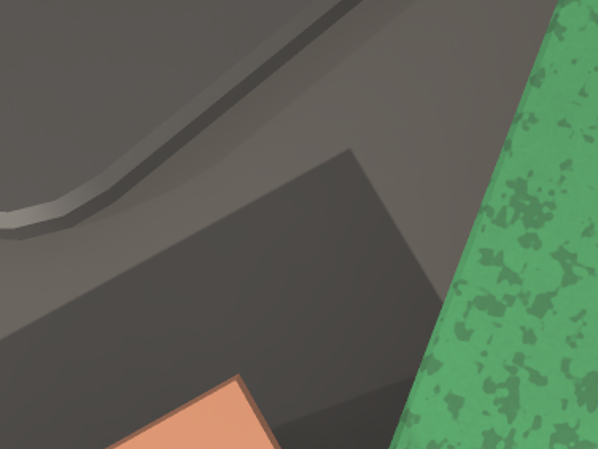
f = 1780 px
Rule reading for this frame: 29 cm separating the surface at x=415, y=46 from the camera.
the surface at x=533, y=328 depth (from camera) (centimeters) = 24.1
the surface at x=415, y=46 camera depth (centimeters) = 29
